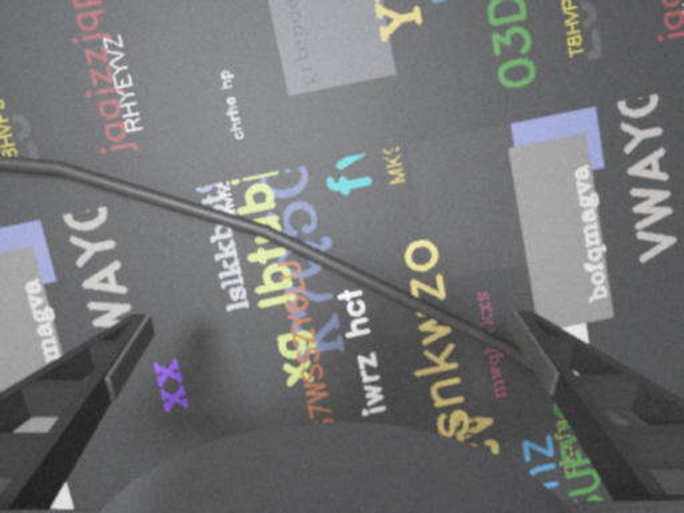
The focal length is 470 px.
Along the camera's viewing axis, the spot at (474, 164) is 140 mm out.
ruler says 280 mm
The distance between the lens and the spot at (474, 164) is 280 mm.
